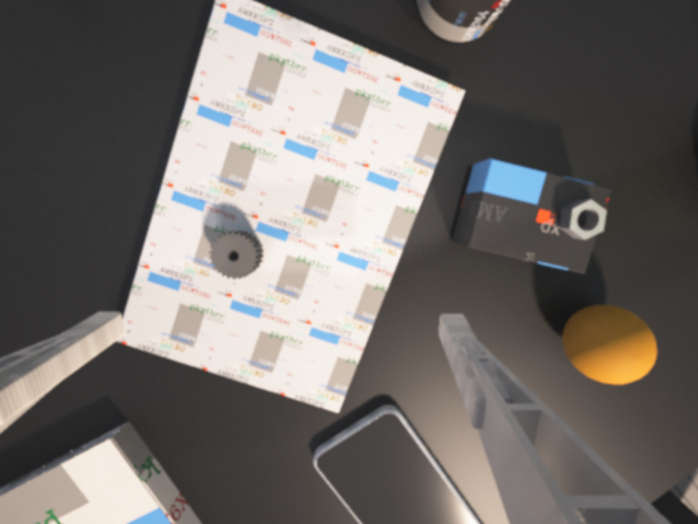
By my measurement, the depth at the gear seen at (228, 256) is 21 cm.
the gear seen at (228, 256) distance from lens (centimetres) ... 21
